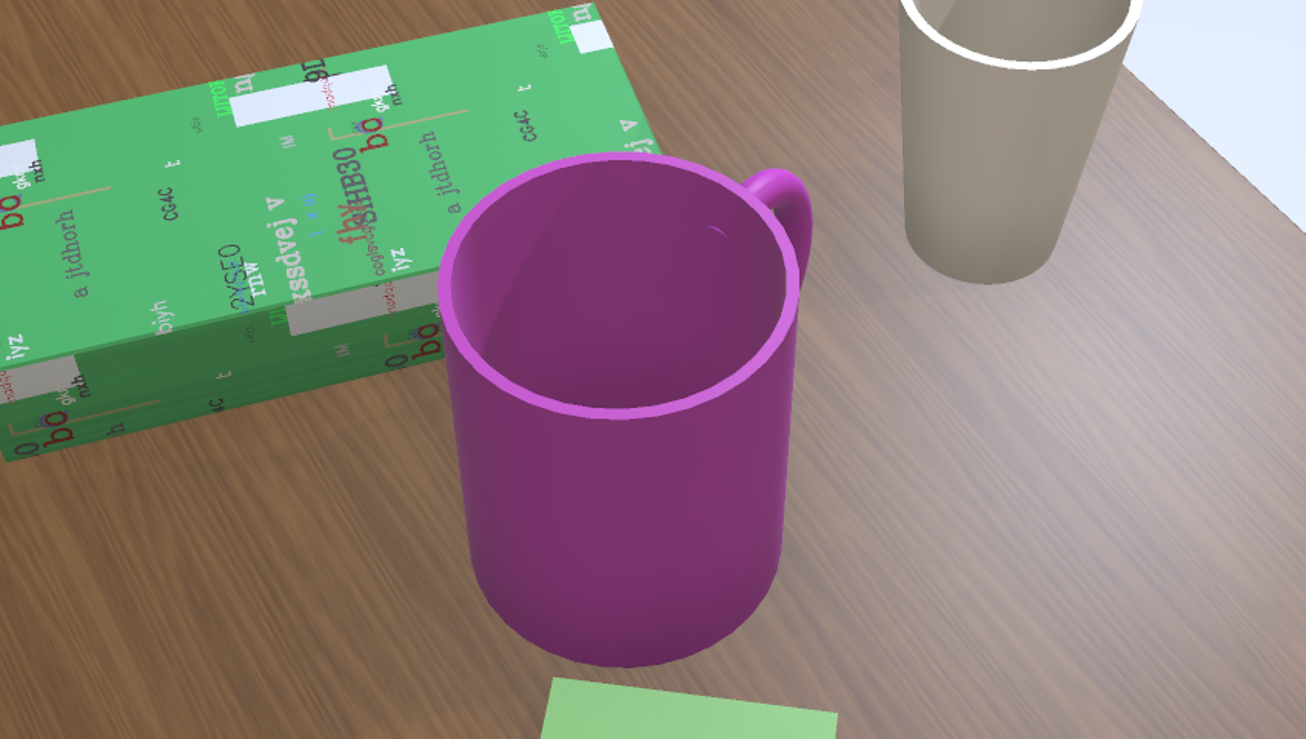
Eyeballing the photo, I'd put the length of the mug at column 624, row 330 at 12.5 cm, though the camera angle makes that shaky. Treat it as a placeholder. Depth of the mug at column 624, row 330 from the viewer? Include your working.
Actual span ≈ 13.0 cm
Edges: (585, 663), (635, 152)
Span in the image = √((635 - 585)² + (663 - 152)²) = 513 px
Focal length ≈ 2130 px
Depth = focal length · actual span / span in the image = 2130 · 13.0 / 513 = 54.0 cm
